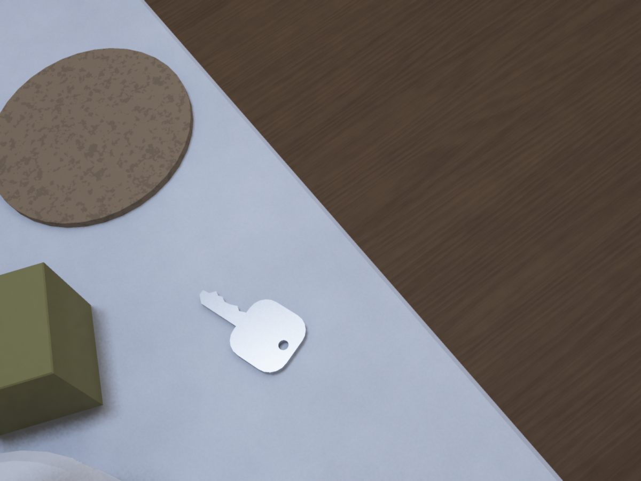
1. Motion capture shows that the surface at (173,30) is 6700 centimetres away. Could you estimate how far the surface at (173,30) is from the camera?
It looks closer to 157 centimetres, so I'd double-check that 6700 centimetres.
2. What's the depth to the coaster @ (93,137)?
Its depth is about 33.2 centimetres.
